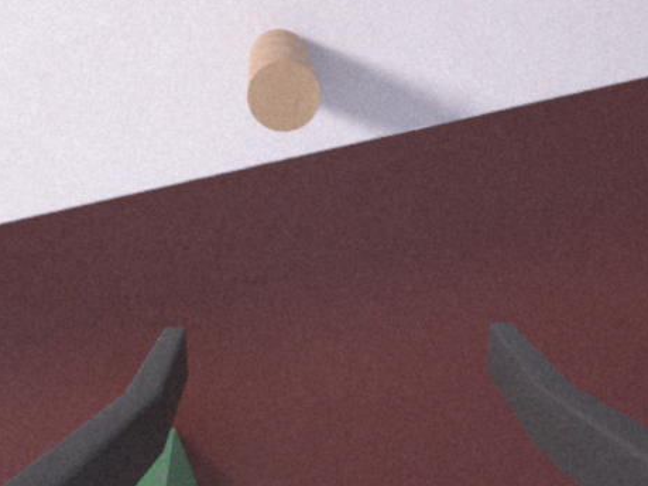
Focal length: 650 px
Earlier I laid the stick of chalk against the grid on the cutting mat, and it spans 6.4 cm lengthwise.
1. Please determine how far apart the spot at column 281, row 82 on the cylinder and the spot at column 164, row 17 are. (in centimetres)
about 11.2 cm
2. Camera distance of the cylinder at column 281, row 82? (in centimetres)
about 31.8 cm
